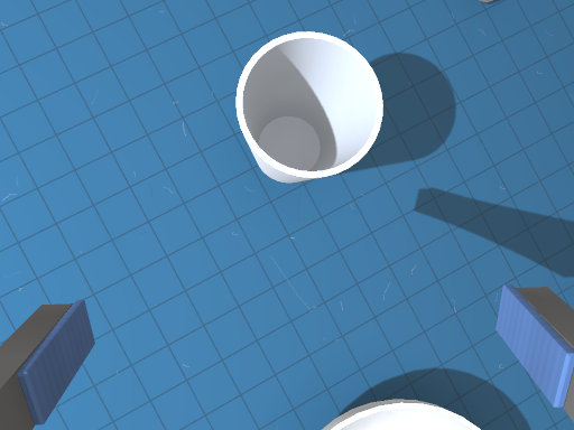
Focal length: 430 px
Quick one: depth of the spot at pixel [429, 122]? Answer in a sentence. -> The range from the camera to the spot at pixel [429, 122] is 30.2 centimeters.
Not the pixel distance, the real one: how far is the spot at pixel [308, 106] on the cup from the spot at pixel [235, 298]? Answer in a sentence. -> Measured point to point, the spot at pixel [308, 106] on the cup and the spot at pixel [235, 298] are 13.2 centimeters apart.
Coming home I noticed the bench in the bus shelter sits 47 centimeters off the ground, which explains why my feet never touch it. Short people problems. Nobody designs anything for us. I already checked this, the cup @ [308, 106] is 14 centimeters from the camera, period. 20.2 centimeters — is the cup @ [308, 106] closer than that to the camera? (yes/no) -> Yes.
